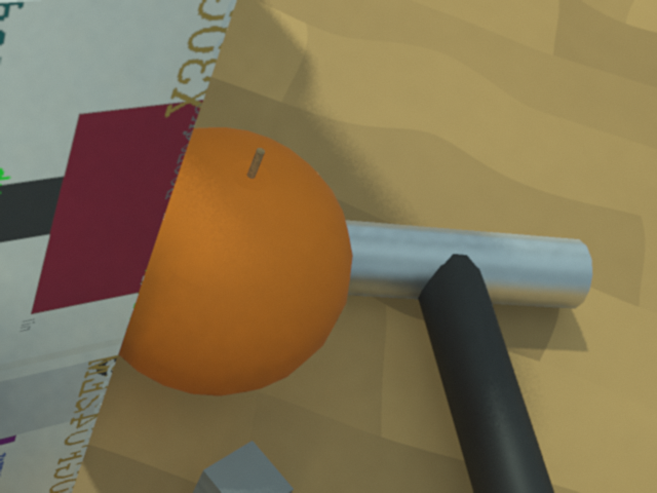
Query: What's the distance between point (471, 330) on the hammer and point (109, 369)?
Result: approx. 0.152 m
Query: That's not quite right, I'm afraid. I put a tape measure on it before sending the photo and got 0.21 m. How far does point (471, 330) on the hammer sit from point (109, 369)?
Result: 0.21 m
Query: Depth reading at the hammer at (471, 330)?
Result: approx. 0.583 m
